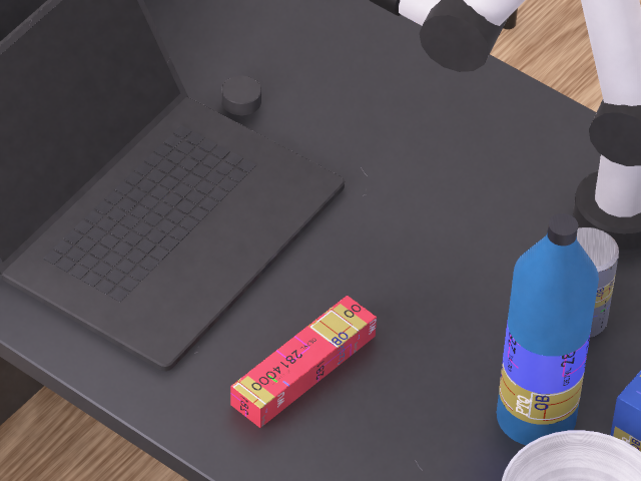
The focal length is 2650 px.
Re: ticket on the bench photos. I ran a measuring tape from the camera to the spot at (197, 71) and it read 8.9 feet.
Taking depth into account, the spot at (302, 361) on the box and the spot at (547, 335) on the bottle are 0.8 feet apart.
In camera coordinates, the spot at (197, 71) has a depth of 8.9 feet.
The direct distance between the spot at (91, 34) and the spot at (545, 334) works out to 1.9 feet.
